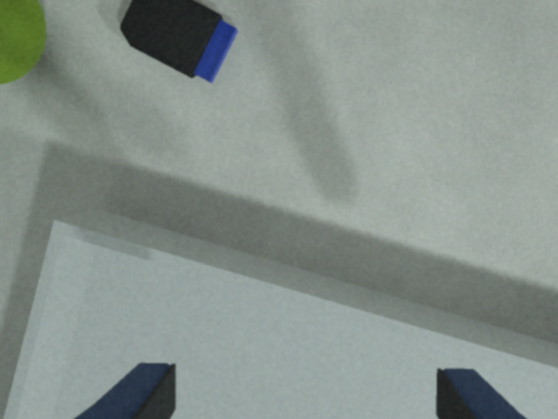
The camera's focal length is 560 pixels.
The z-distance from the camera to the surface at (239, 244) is 22 cm.
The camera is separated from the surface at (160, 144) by 22 cm.
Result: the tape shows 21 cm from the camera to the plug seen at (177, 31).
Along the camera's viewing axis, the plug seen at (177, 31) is 21 cm out.
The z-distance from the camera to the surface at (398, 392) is 22 cm.
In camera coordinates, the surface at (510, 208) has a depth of 22 cm.
